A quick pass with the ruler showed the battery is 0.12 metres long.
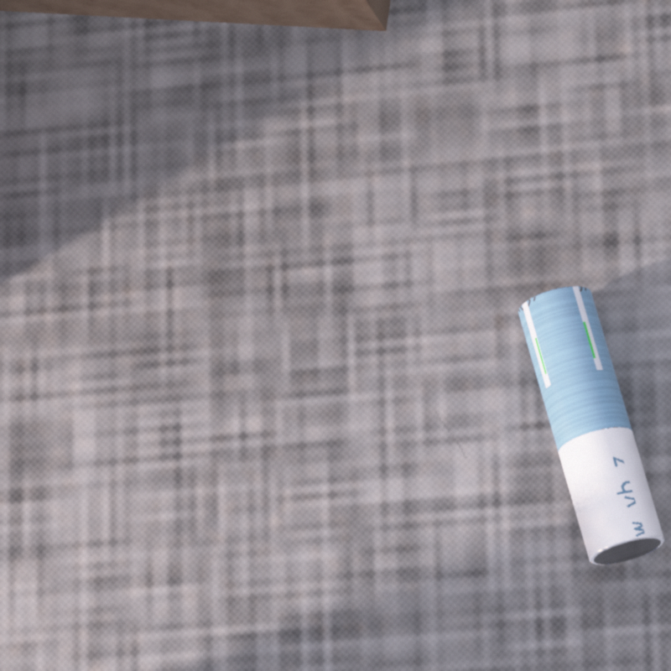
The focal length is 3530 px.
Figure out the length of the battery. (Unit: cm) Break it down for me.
Actual size ≈ 12.0 cm (your figure)
So the length is 12.0 cm.
